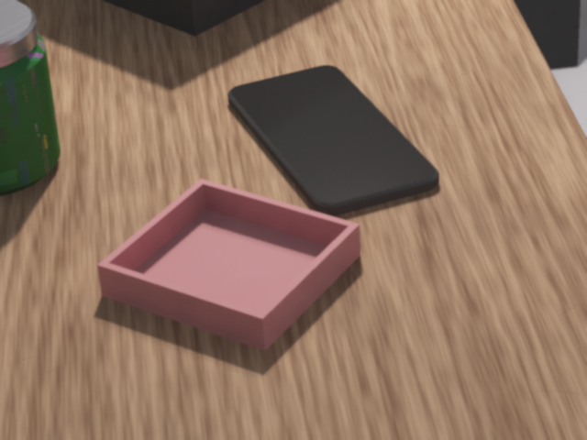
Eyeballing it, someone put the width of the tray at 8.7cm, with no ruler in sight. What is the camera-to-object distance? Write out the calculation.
Actual span: about 10.9 cm
Edges: (132, 235), (324, 290)
Apparent span = sqrt((324 - 132)^2 + (290 - 235)^2) = 200 px
Focal length: about 1710 px
Depth = focal length * actual span / apparent span = 1710 * 10.9 / 200 = 93.2 cm
